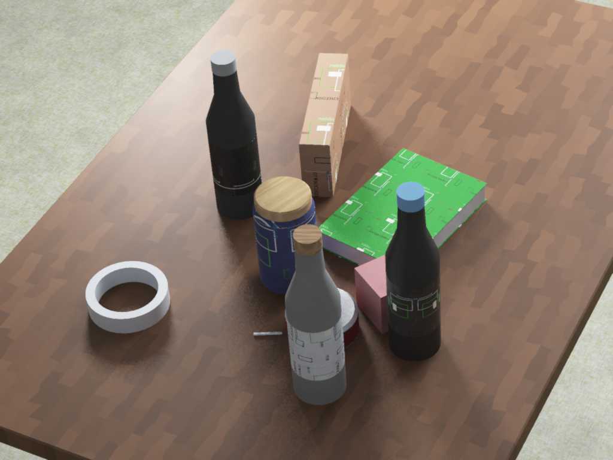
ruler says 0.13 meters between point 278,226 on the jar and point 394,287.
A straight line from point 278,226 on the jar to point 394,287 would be 0.13 meters long.
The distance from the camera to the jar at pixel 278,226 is 1.5 meters.
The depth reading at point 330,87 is 1.68 meters.
